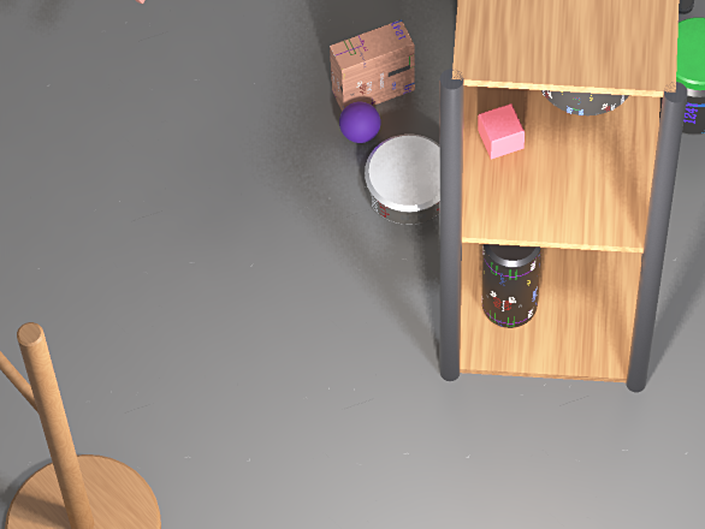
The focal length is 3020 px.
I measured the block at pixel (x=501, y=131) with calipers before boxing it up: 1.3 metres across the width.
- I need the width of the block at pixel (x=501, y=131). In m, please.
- 1.3 metres can't be right. It looks like about 0.04 metres.
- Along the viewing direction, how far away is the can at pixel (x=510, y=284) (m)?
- roughly 2.76 metres
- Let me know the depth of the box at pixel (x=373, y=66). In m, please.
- roughly 2.9 metres
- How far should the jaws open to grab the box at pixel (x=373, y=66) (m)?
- roughly 0.08 metres
